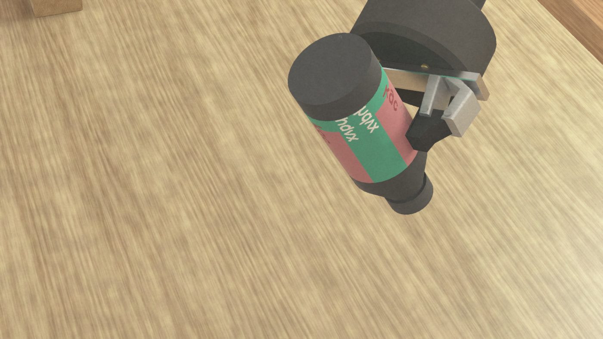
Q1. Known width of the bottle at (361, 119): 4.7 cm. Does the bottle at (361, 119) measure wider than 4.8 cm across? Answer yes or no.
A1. No

